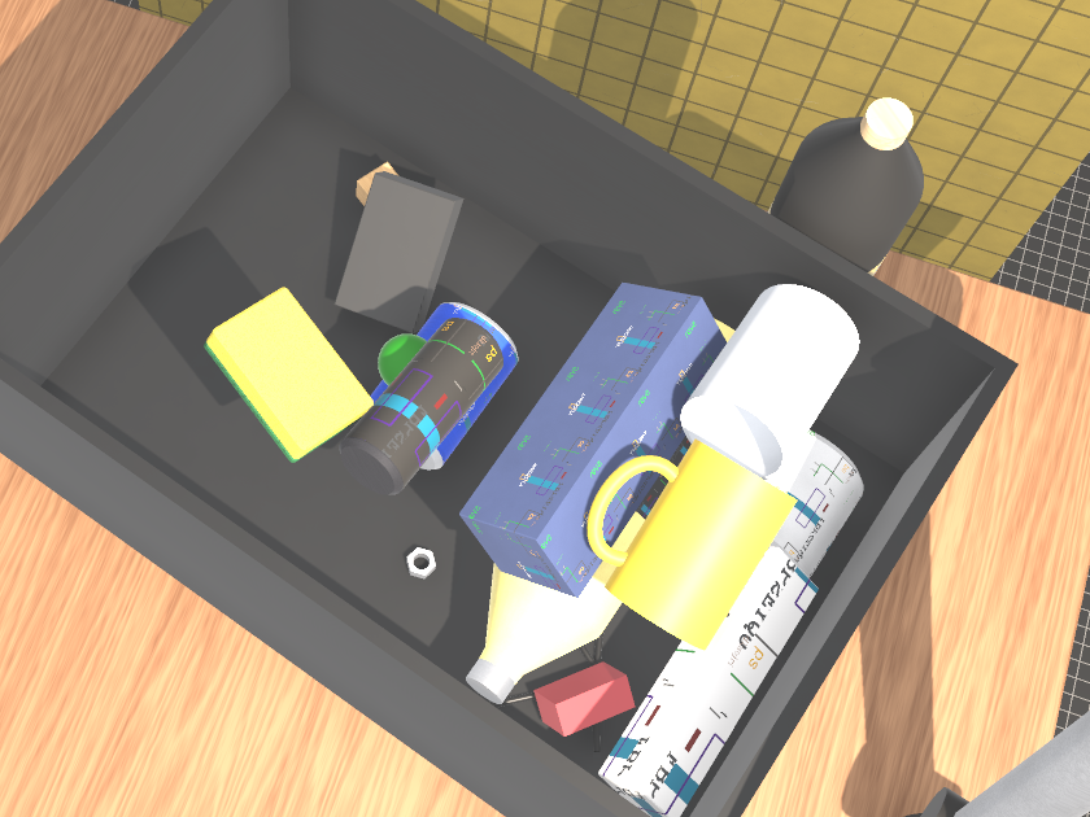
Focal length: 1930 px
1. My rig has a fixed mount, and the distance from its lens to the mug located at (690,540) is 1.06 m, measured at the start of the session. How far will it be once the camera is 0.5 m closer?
0.56 m
